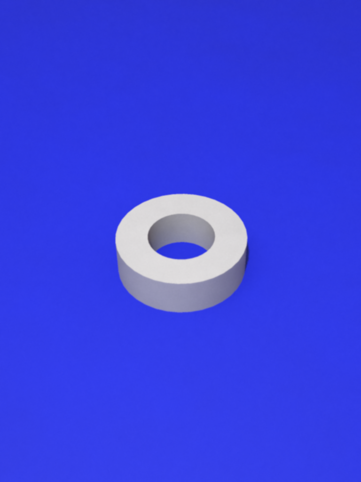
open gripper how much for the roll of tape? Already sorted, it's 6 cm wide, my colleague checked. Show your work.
Real size = 6.0 cm (as stated)
Answer: 6.0 cm
